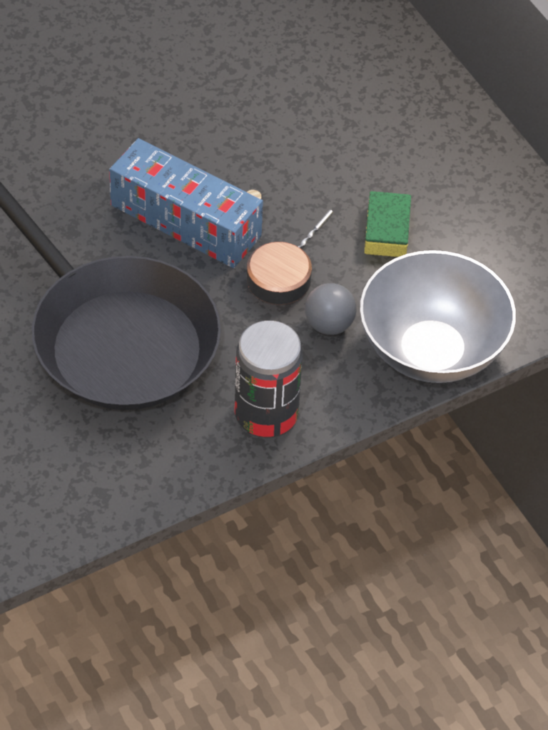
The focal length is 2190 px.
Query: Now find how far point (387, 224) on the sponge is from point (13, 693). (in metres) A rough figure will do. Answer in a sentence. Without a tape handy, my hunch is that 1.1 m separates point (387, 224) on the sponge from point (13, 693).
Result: The segment joining point (387, 224) on the sponge and point (13, 693) has a length of 1 m.
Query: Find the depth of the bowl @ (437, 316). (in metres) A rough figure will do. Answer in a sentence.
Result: Relative to the camera, the bowl @ (437, 316) sits at a depth of 2.9 m.
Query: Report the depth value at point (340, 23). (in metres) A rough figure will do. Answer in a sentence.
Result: The camera is separated from point (340, 23) by 3.2 m.
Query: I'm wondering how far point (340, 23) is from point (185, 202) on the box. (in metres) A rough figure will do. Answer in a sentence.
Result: A string stretched from point (185, 202) on the box to point (340, 23) would measure 0.5 m.
